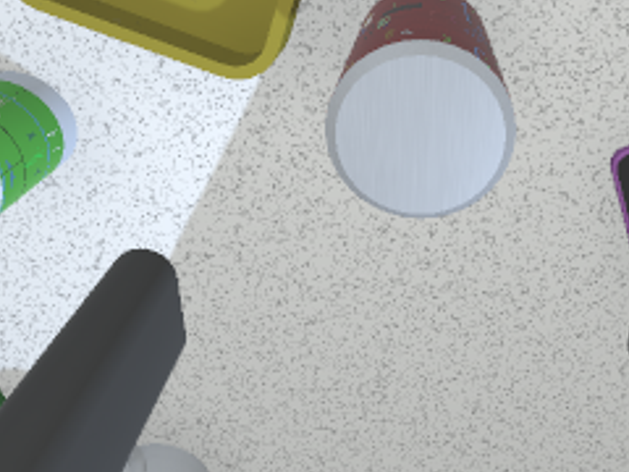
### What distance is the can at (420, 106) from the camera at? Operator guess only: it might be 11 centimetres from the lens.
About 21.2 centimetres.

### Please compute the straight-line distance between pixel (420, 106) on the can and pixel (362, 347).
About 24 centimetres.

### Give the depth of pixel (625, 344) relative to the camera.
About 39.3 centimetres.

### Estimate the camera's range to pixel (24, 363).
About 46.9 centimetres.

